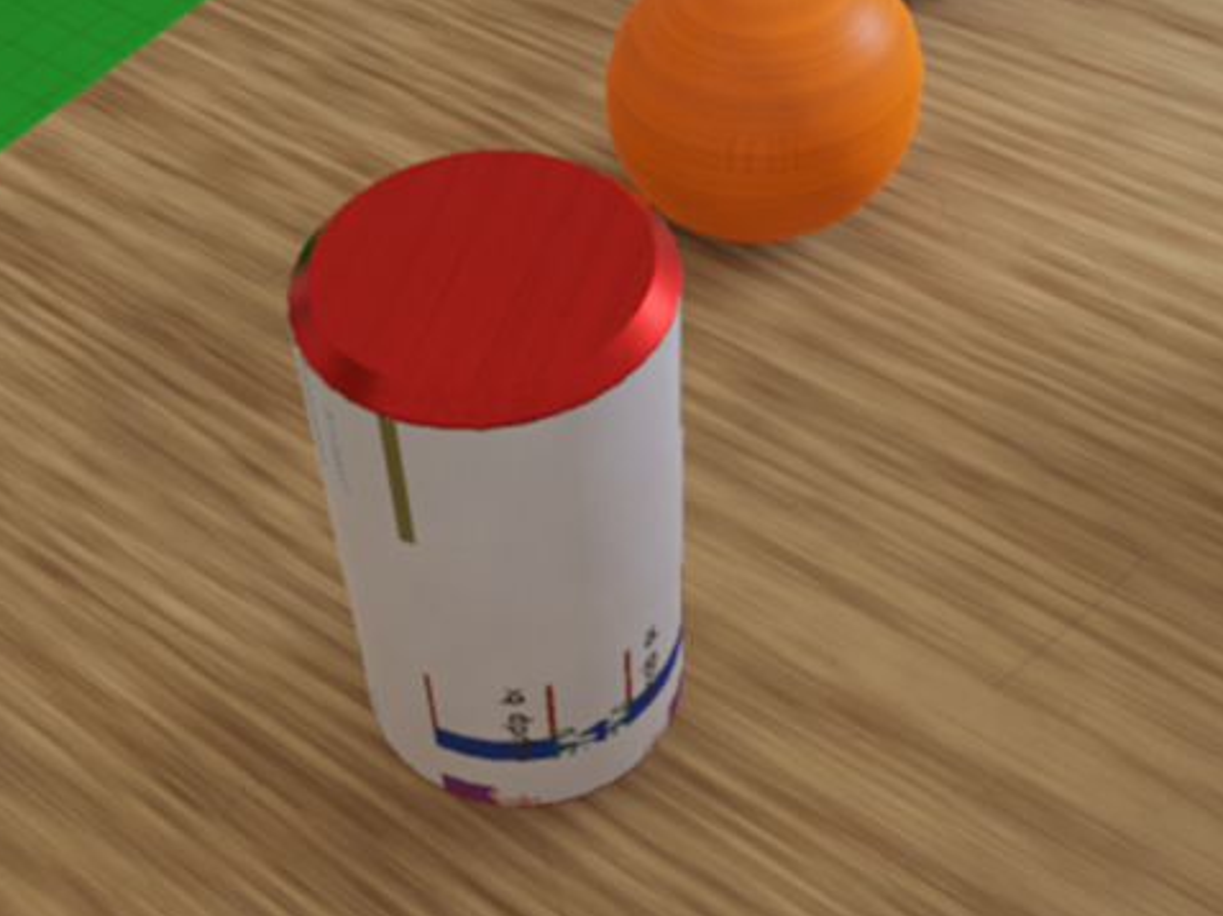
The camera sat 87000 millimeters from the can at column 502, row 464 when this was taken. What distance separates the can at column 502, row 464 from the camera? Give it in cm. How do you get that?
87000 millimeters can't be right, so I'll go by the picture.
Physical size ≈ 6.2 cm
Edge pixels: (323, 477), (679, 477)
Size in pixels = 679 - 323 = 356 px
Focal length ≈ 1900 px
Distance from the camera = focal length × physical size / size in pixels = 1900 × 6.2 / 356 = 33.1 cm
